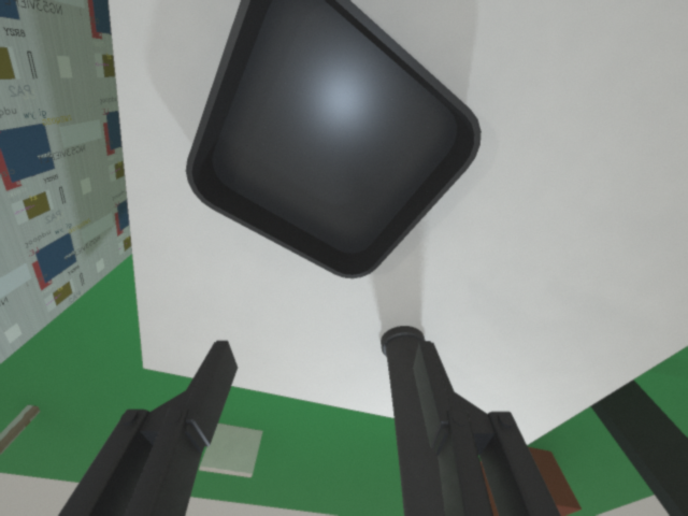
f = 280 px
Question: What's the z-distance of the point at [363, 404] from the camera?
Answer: 71.2 centimetres.

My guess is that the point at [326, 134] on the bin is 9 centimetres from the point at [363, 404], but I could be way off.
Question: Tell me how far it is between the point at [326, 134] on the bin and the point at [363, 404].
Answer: 64.8 centimetres.

